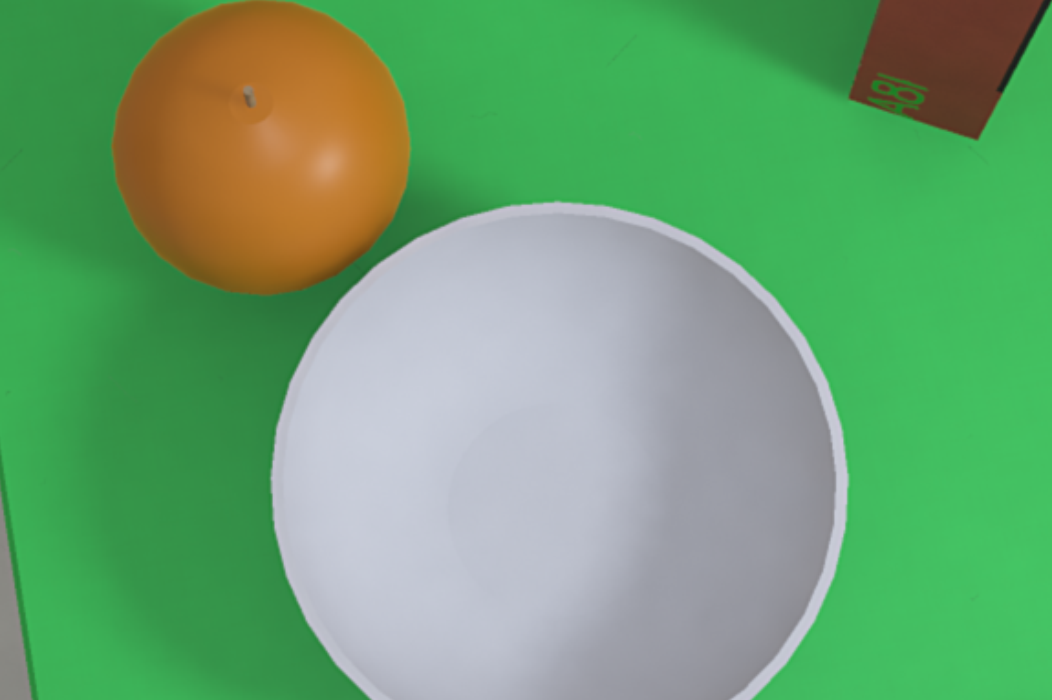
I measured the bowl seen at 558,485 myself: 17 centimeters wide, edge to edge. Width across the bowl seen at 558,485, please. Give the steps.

Real size = 17.0 cm (given)
There's nothing to calculate: the width is 17.0 cm.
